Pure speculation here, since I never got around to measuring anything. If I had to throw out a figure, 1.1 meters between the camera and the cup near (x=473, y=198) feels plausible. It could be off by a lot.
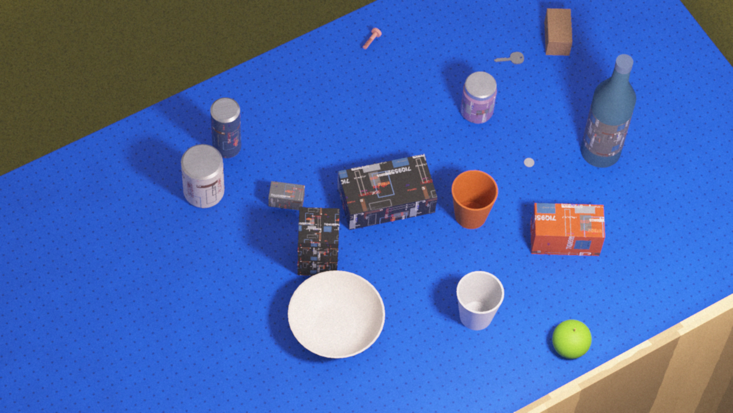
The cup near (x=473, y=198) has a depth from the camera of 3.7 meters.
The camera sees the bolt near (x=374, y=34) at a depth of 3.9 meters.
